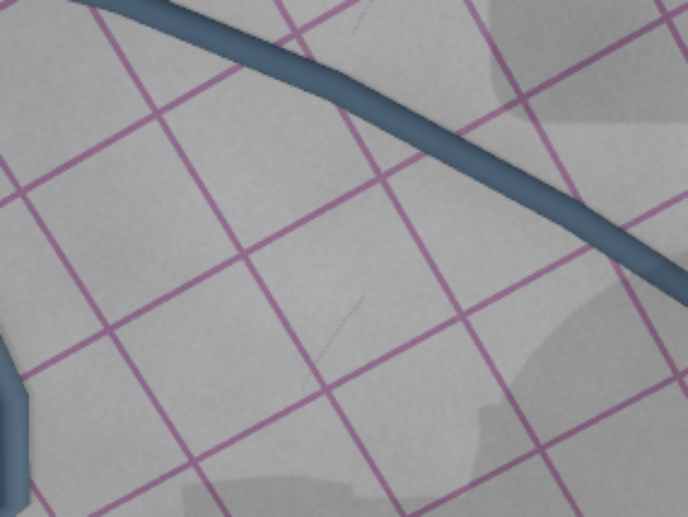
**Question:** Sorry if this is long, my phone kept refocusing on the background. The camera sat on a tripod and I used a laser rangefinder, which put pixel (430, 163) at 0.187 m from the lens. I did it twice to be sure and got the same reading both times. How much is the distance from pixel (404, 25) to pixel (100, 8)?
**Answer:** 0.034 m.

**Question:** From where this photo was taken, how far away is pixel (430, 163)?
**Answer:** 0.187 m.

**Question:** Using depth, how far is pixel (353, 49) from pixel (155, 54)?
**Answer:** 0.023 m.

